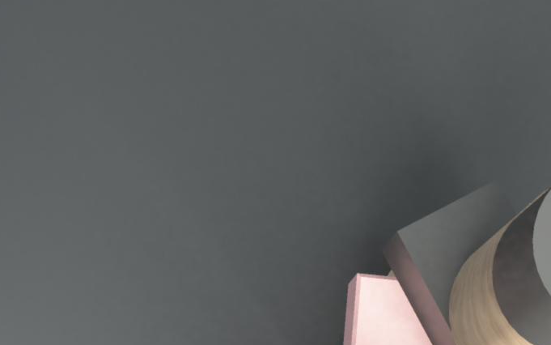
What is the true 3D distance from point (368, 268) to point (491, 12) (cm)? 9.4 cm
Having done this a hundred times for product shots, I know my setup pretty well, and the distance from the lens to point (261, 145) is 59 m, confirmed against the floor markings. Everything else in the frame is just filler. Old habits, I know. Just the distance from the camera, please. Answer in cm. Roughly 59.4 cm. The 59 m figure must have the wrong number or unit.
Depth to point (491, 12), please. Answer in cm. 60.8 cm
